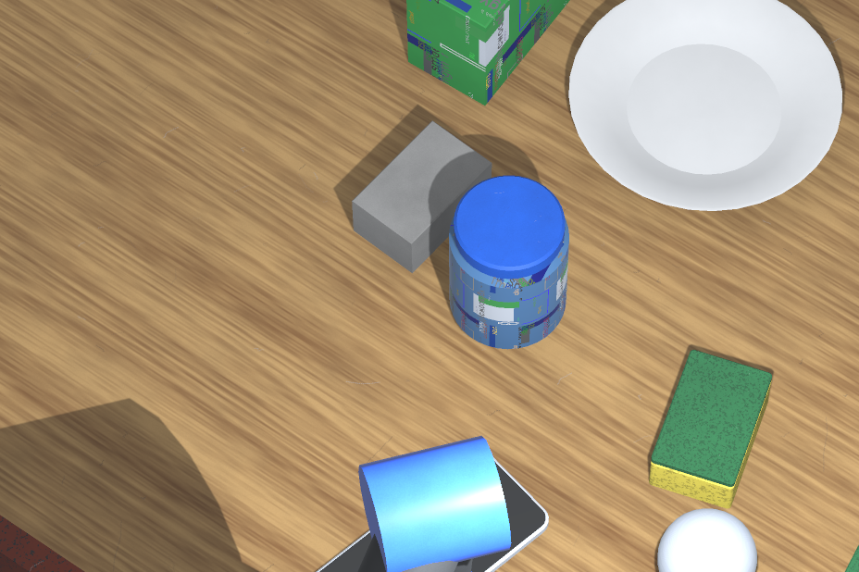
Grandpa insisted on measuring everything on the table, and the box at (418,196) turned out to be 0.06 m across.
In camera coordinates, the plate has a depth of 2.6 m.
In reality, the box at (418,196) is 0.06 m wide.
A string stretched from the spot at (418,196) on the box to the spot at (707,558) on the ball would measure 0.35 m.
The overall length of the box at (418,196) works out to 0.1 m.
